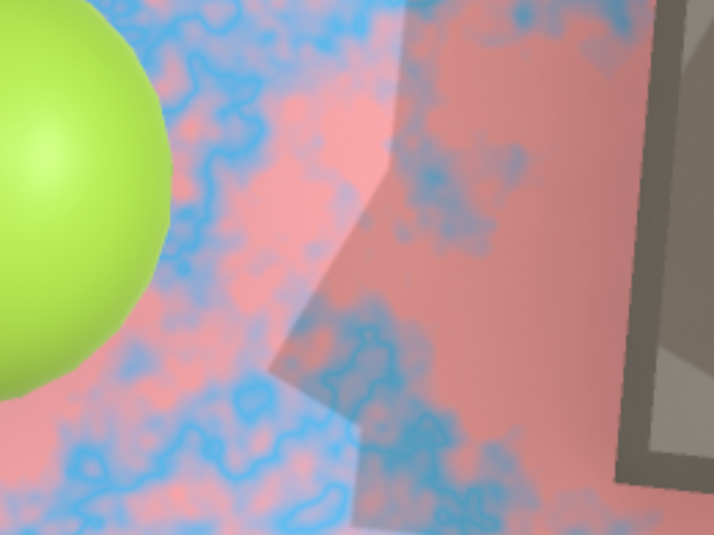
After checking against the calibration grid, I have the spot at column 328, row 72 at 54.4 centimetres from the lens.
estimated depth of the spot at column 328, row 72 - 54.4 centimetres.
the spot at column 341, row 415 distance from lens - 53.3 centimetres.
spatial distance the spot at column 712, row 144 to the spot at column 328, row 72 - 7.9 centimetres.
